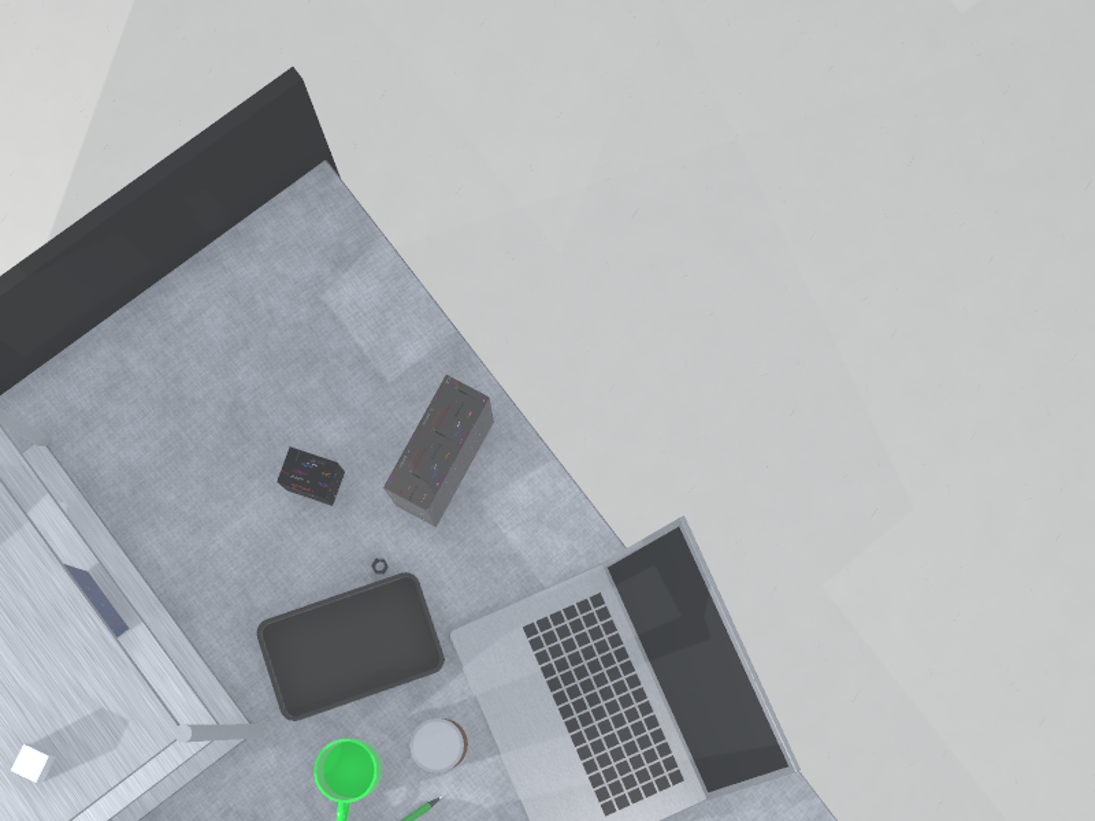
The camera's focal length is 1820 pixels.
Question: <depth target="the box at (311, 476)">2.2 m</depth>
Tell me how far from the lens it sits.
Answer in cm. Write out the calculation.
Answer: Depth ≈ 220.0 cm (your figure)
So the depth is 220.0 cm.
